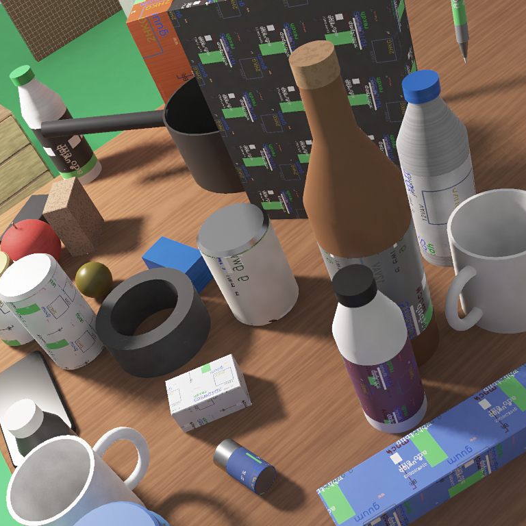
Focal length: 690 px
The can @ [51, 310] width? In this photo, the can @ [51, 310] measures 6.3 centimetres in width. 6.3 centimetres.
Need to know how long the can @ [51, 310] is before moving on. 13.1 centimetres.
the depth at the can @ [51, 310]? 68.7 centimetres.
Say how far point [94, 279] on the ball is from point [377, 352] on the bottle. 40.2 centimetres.
